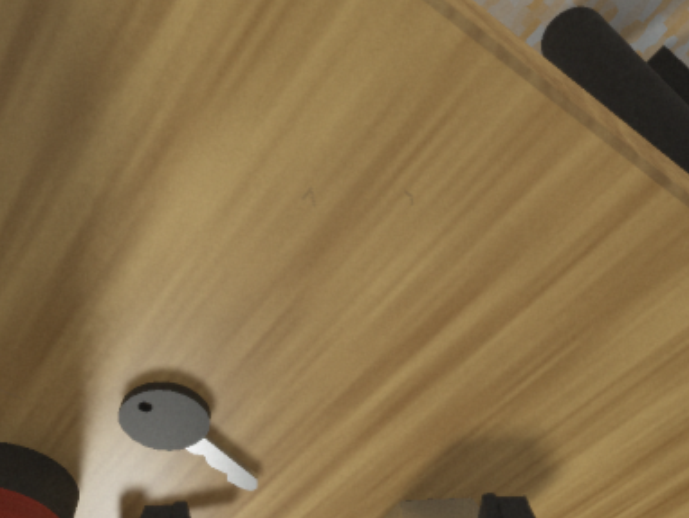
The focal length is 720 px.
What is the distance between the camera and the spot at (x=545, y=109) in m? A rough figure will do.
0.15
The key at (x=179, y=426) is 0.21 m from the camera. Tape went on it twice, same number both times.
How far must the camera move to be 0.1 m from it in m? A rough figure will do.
0.11
